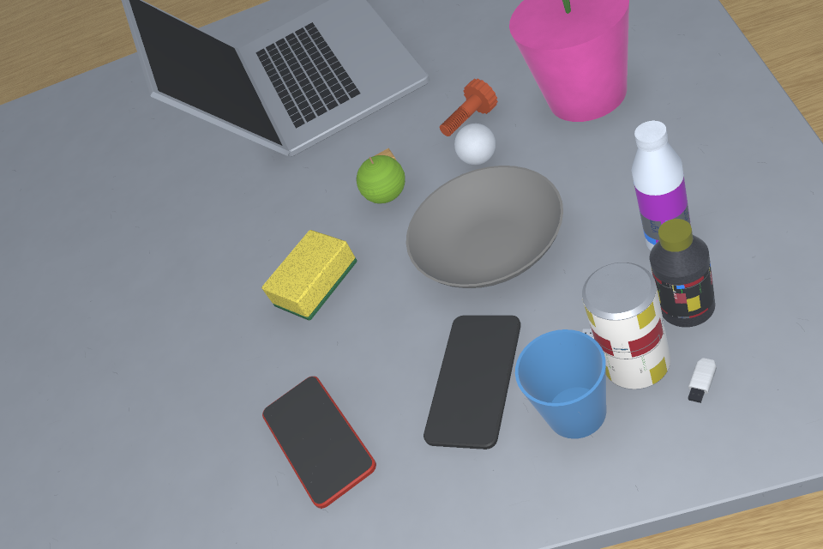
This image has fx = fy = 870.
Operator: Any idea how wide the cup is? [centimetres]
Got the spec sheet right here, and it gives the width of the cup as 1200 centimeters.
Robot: About 8.2 centimeters, going by the photo. Is 1200 centimeters a typo?
